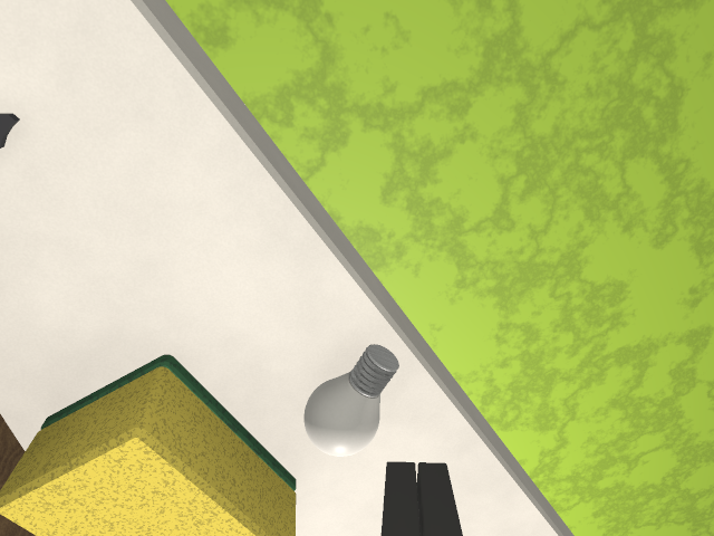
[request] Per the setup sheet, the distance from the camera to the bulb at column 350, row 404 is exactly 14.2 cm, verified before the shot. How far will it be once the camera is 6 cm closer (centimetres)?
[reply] 8.2 cm
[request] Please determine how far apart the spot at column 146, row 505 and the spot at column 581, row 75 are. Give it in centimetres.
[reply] ~71.5 cm
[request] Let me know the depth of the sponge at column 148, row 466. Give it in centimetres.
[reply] ~12.7 cm
